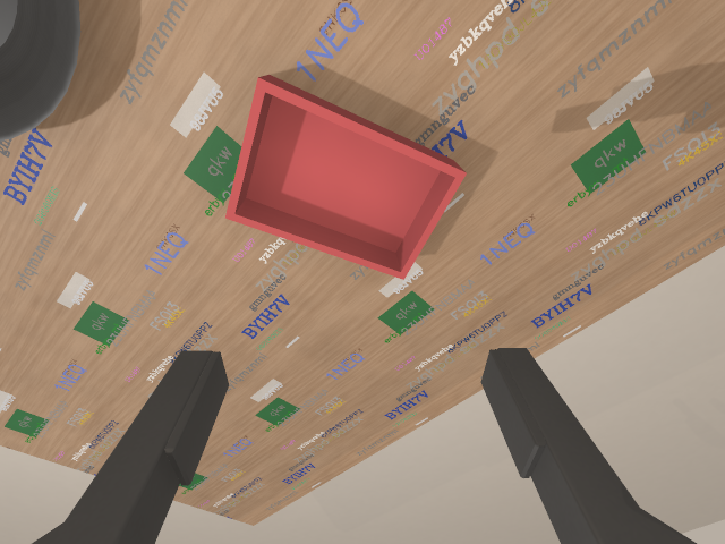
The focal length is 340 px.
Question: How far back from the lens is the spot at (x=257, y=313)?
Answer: 30cm

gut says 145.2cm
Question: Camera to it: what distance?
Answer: 30cm

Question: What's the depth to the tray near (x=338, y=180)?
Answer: 23.6cm

